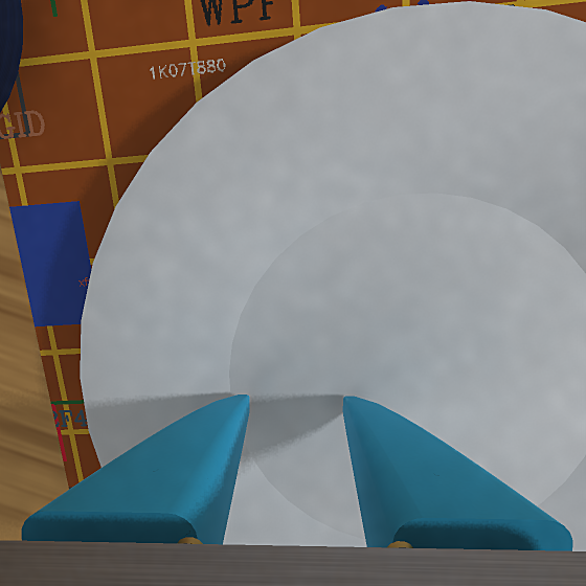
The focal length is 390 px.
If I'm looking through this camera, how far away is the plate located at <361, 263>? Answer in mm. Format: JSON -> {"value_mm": 134}
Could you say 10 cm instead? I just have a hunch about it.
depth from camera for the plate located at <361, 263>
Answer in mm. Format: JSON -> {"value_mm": 134}
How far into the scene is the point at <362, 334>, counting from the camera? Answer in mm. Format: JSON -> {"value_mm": 139}
